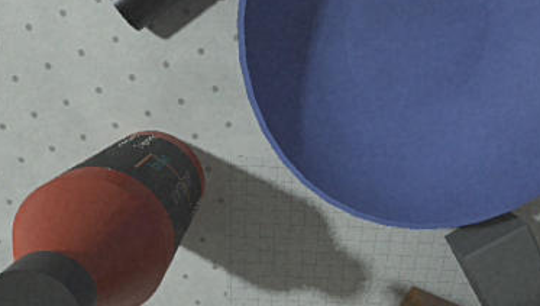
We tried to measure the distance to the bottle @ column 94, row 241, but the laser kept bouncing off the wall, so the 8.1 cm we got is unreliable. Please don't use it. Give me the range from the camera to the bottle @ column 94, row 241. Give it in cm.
14.9 cm
